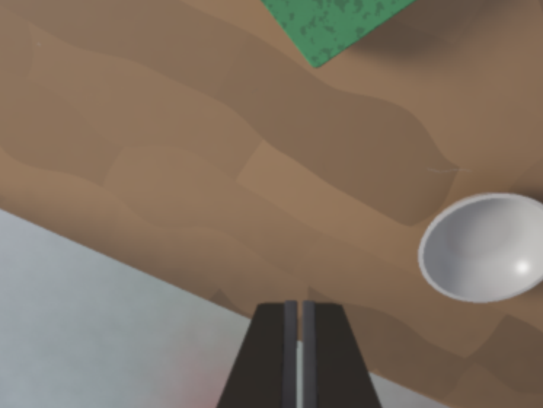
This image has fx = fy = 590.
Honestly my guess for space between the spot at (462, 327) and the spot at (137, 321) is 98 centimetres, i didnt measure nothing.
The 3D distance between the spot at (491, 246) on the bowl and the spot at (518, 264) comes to 2 centimetres.
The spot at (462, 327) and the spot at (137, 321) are 104 centimetres apart.
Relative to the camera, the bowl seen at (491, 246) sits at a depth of 39 centimetres.
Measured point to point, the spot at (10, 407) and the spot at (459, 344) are 148 centimetres apart.
